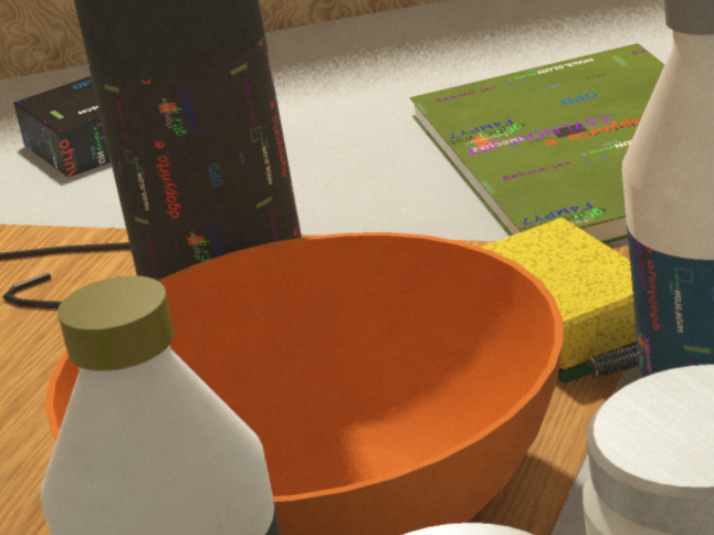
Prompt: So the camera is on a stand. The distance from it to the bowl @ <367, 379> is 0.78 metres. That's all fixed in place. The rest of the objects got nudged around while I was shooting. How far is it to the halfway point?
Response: 0.39 metres

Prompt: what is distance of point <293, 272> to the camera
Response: 0.787 metres

